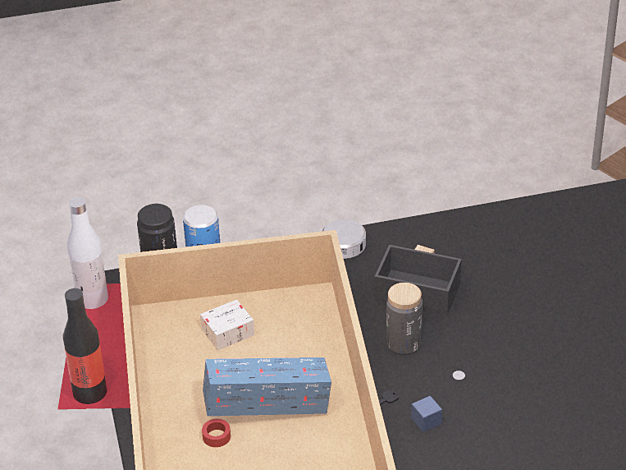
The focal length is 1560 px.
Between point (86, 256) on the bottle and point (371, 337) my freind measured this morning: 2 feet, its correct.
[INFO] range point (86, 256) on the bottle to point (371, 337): 2 feet
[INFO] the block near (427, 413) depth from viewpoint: 10 feet
